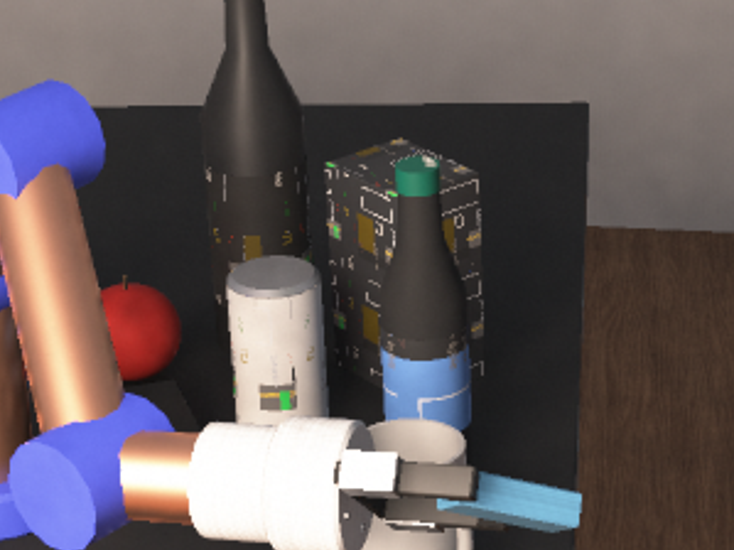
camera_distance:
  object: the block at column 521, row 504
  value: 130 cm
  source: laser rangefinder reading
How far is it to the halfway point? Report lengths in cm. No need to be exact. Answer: 65
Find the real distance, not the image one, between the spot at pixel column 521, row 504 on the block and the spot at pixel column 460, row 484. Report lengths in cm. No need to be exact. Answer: 4
